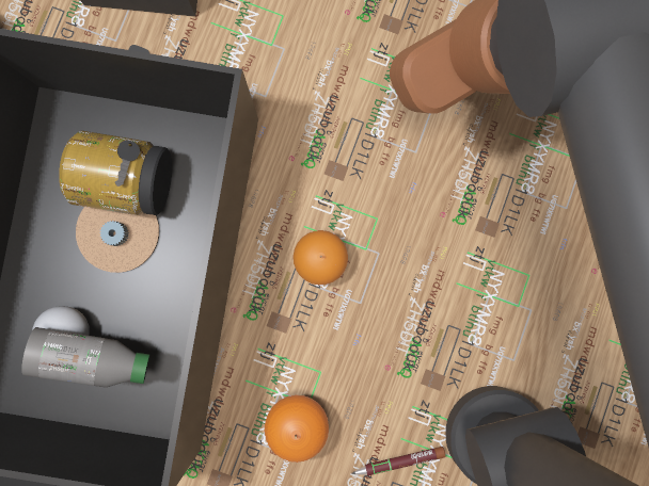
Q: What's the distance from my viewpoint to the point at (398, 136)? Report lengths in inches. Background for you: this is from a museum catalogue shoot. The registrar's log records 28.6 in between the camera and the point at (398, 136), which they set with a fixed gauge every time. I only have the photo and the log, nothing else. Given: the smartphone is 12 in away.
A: 28.6 in.
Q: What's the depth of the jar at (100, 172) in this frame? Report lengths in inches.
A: About 24.9 in.
